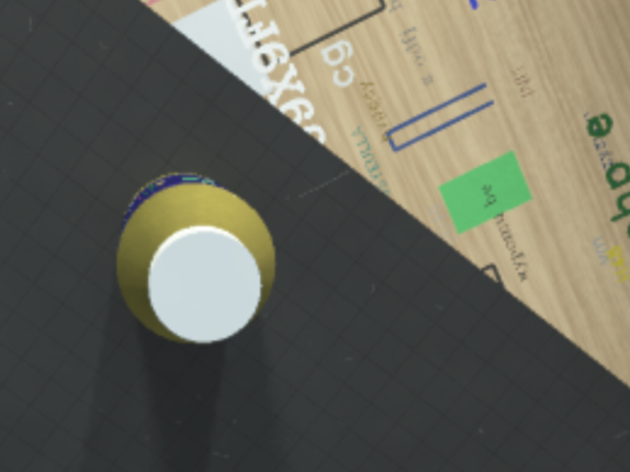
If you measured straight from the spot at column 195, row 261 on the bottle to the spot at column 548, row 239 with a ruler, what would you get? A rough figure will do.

I get 21 cm.

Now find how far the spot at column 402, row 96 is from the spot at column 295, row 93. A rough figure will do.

4 cm

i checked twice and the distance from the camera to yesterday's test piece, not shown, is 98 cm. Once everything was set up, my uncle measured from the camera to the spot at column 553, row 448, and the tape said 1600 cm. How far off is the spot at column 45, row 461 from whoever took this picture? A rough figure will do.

Estimated at 39 cm.

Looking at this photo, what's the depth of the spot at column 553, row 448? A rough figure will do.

It looks closer to 43 cm, so I'd double-check that 1600 cm.

